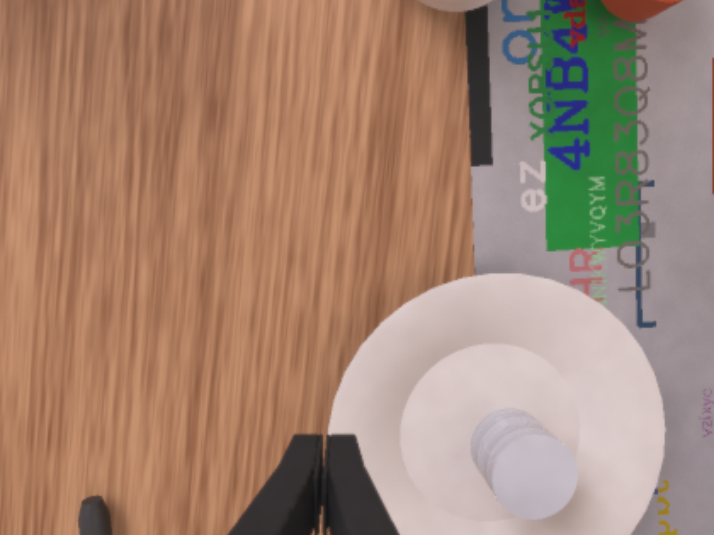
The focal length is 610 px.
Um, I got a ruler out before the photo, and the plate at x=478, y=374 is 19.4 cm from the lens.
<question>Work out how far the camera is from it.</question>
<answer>19.4 cm</answer>
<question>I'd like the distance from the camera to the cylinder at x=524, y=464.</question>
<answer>17.4 cm</answer>
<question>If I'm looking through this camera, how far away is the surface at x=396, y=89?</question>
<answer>18.6 cm</answer>
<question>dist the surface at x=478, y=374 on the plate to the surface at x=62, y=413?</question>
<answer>13 cm</answer>
